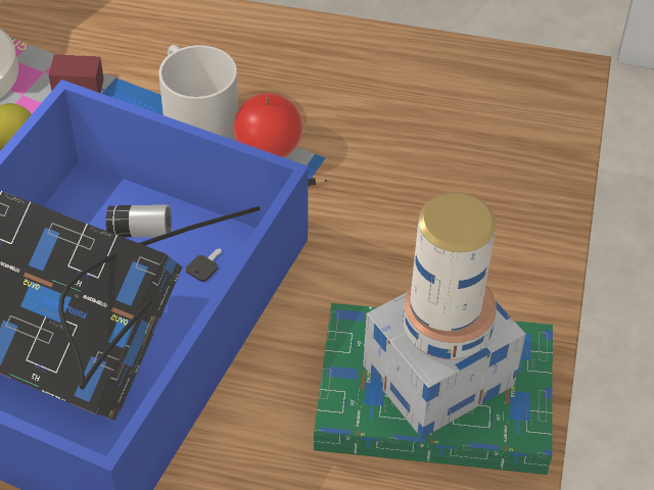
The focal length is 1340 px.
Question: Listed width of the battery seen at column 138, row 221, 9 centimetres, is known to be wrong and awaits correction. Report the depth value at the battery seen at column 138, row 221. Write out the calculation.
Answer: True span ≈ 3.2 cm
Edge pixels: (138, 205), (138, 237)
Span in the image = 237 - 205 = 32 px
Depth = focal length · true span / span in the image = 1340 · 3.2 / 32 = 134.0 cm
